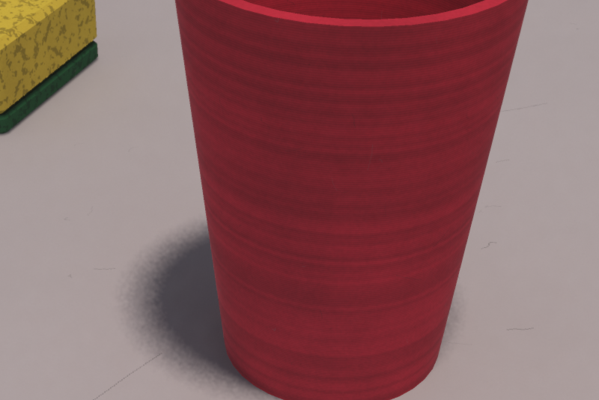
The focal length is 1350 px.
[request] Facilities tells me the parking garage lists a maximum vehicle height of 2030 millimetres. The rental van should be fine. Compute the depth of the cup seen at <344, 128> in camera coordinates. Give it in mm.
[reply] Depth: 246 millimetres.
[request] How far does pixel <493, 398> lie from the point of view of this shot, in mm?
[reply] Somewhere near 297 millimetres.
